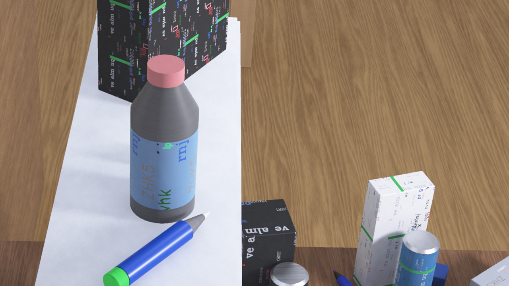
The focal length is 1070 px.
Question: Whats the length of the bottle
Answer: About 147 millimetres.

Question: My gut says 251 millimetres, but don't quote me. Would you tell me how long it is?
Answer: About 147 millimetres.

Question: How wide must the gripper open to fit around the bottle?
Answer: About 55 millimetres.

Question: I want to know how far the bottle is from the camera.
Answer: About 861 millimetres.

